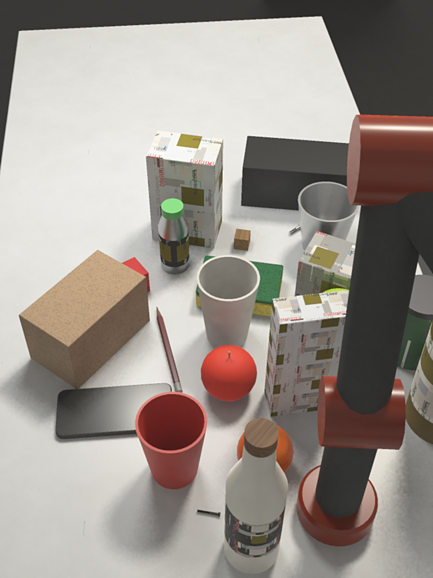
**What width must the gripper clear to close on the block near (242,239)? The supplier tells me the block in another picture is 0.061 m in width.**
0.024 m

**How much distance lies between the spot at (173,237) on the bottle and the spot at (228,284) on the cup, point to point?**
0.109 m

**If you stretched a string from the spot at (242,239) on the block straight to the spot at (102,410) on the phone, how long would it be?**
0.341 m

